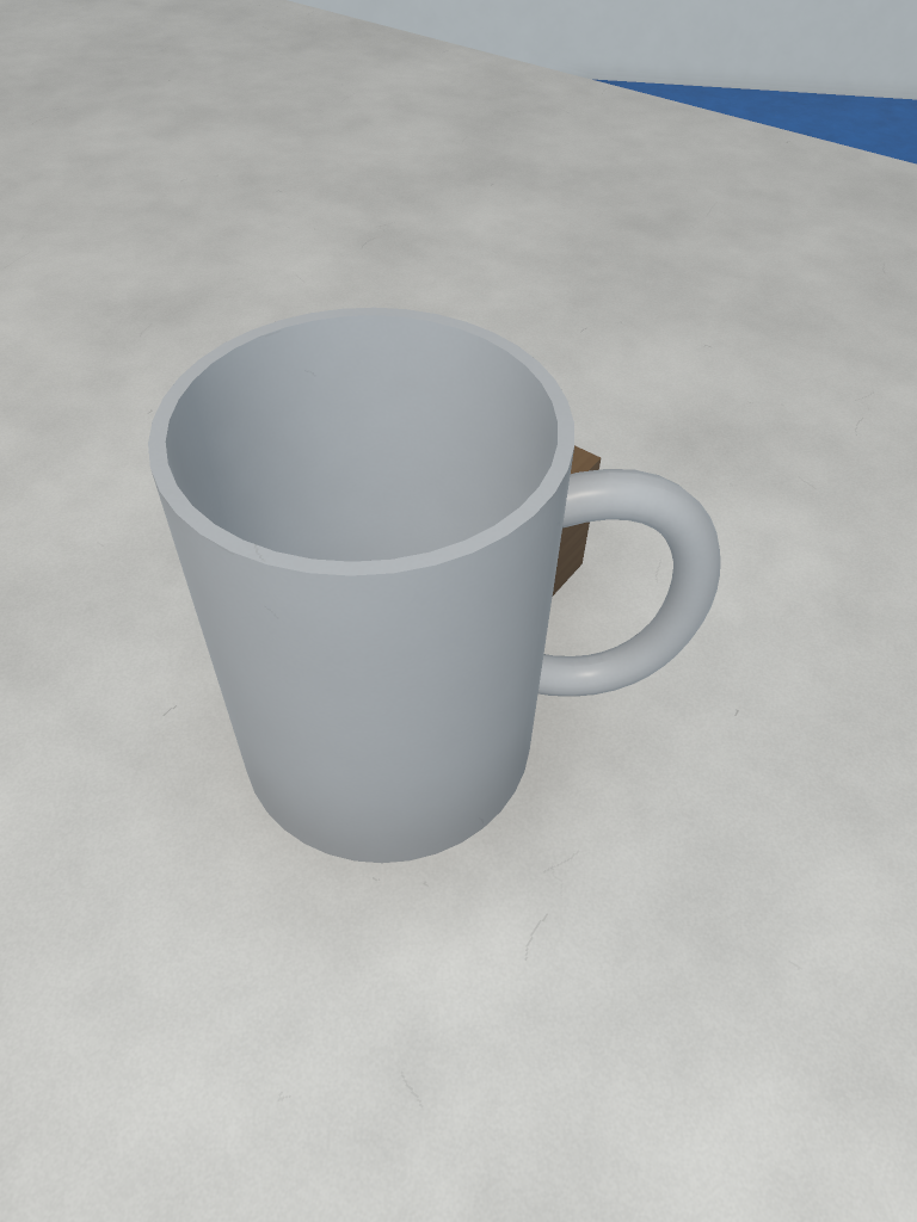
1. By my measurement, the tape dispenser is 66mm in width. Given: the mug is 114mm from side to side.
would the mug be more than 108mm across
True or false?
true
